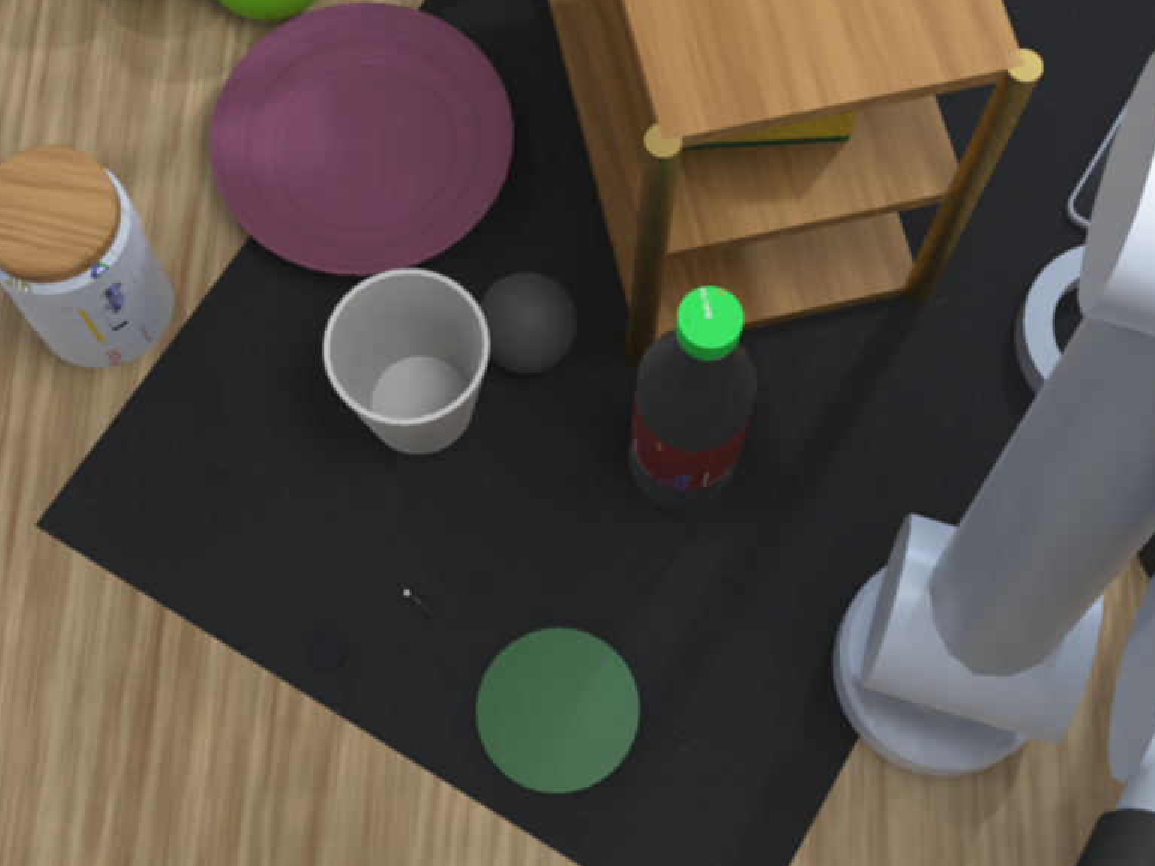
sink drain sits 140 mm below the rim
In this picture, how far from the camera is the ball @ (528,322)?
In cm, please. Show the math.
Physical size ≈ 4.8 cm
Edge pixels: (488, 329), (574, 313)
Size in pixels = √((574 - 488)² + (329 - 313)²) = 87 px
Focal length ≈ 1900 px
Depth = focal length · physical size / size in pixels = 1900 · 4.8 / 87 = 104.8 cm
